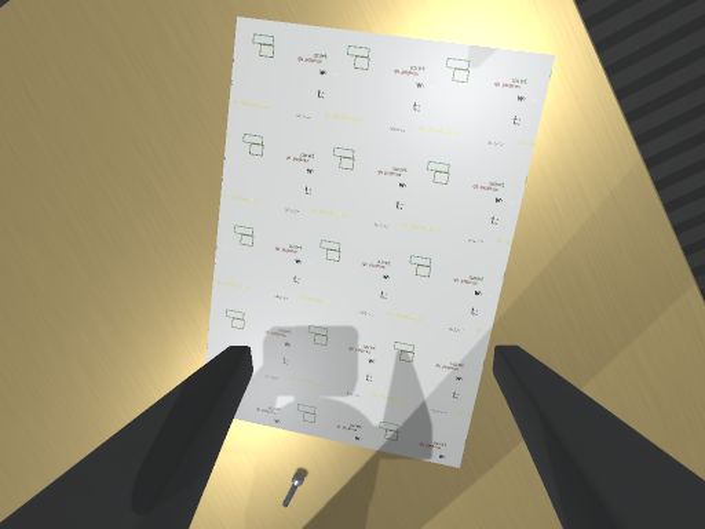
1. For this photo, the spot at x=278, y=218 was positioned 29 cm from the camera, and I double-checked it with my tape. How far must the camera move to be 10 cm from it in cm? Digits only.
19
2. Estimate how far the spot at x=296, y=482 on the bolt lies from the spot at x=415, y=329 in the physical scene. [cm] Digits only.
15.6
